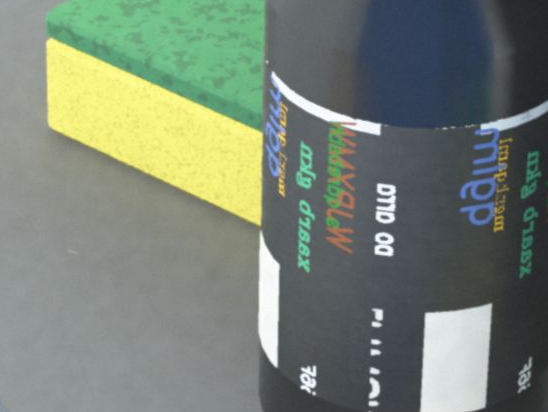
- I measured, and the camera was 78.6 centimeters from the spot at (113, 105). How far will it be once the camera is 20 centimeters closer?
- 58.6 centimeters
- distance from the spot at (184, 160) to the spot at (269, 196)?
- 10.1 centimeters
